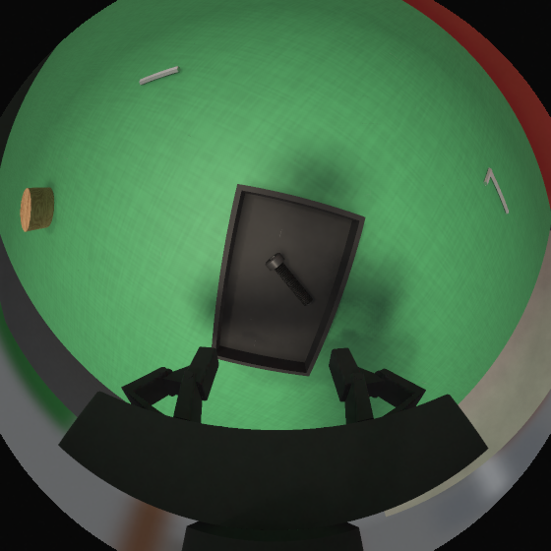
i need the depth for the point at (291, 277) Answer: 12.8 cm
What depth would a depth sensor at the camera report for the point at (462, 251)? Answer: 13 cm
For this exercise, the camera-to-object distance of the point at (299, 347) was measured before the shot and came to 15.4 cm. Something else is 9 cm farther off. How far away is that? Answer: 24.4 cm
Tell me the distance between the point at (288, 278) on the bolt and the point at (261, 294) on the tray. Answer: 2.6 cm
